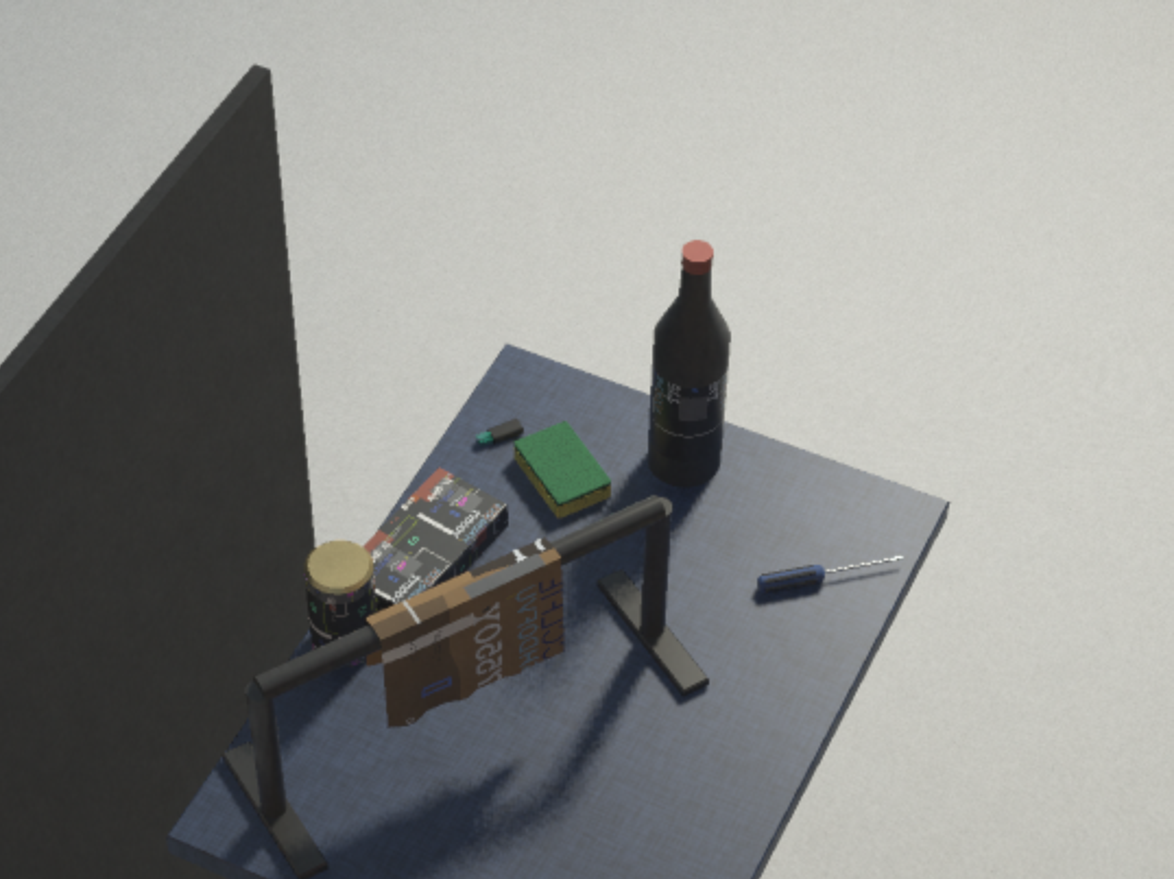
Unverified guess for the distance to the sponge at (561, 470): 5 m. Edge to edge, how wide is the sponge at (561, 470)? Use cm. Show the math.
Distance: about 280.7 cm
Endpoints: (535, 488), (587, 451)
Size in pixels = sqrt((587 - 535)^2 + (488 - 451)^2) = 64 px
Focal length: about 2750 px
Actual size = distance * size in pixels / focal length = 280.7 * 64 / 2750 = 6.5 cm
